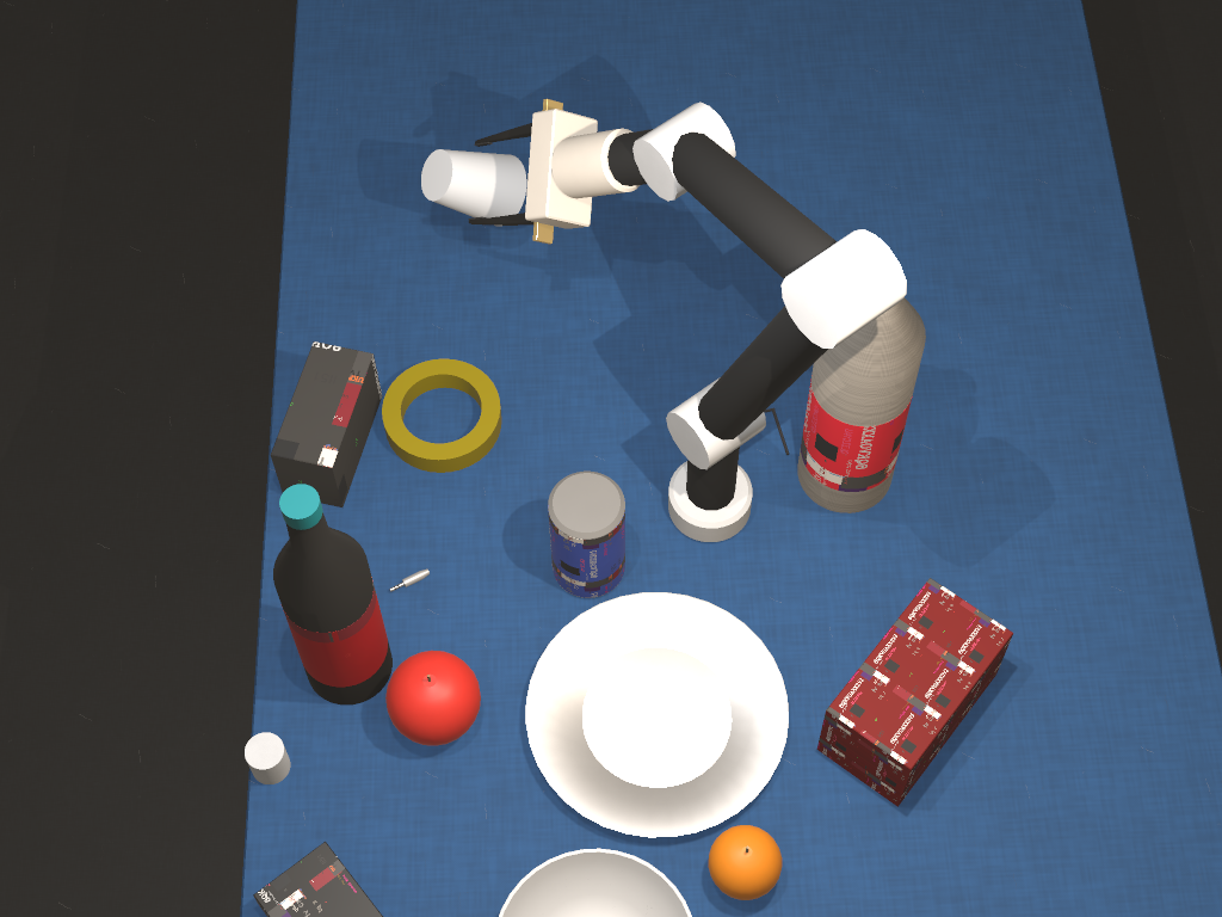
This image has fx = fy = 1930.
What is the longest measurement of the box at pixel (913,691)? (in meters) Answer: 0.2
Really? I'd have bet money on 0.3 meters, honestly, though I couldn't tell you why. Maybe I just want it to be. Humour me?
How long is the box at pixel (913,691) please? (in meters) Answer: 0.2
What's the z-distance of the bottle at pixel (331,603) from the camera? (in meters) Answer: 1.5
